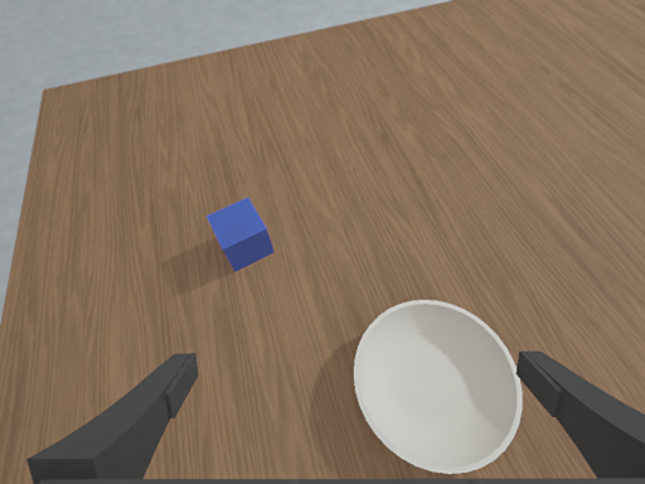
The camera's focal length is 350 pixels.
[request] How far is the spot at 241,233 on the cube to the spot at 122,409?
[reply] about 18.7 centimetres
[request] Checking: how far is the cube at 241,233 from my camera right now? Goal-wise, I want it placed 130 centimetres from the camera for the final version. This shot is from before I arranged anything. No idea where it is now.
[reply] about 27.1 centimetres
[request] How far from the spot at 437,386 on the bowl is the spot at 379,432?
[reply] about 5.5 centimetres
